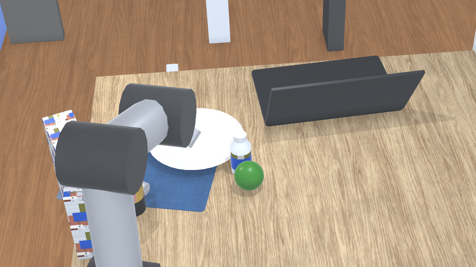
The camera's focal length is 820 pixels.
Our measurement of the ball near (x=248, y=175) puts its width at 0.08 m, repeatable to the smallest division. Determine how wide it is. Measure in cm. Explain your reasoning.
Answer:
Real size = 8.0 cm (your figure)
So the width is 8.0 cm.
